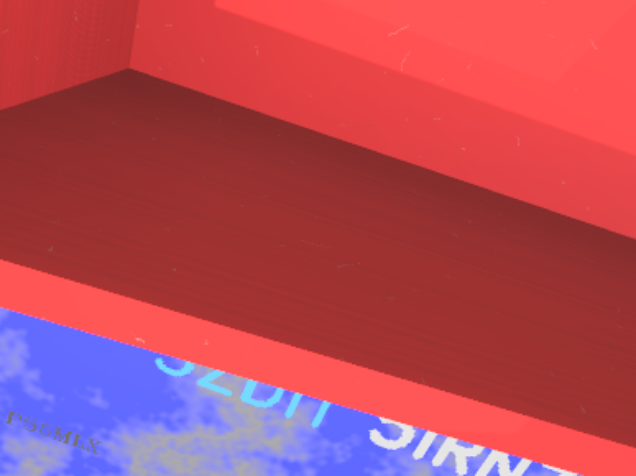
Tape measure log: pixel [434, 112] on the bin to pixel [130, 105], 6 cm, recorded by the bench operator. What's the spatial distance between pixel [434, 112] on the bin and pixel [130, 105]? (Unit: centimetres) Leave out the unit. 6
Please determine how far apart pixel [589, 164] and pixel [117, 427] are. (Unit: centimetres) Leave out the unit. 15
